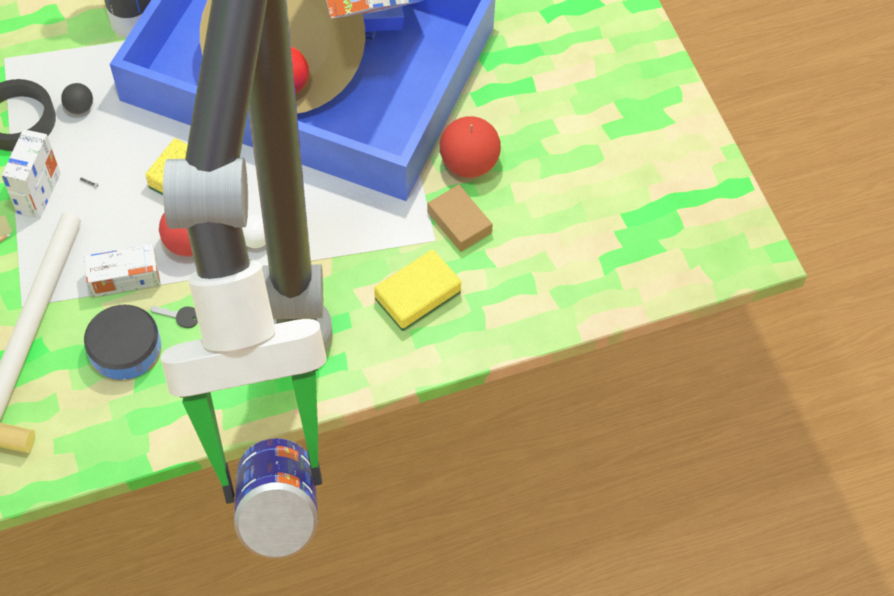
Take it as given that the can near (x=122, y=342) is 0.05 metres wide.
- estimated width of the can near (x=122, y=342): 0.05 metres.
